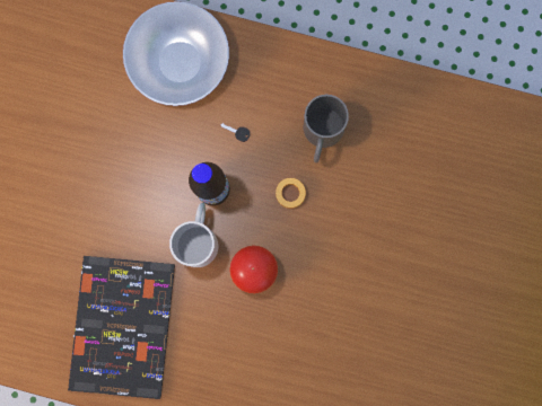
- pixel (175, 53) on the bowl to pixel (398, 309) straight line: 2 feet
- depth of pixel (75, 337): 5.5 feet
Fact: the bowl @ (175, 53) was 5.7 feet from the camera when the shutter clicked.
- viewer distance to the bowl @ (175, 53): 5.7 feet
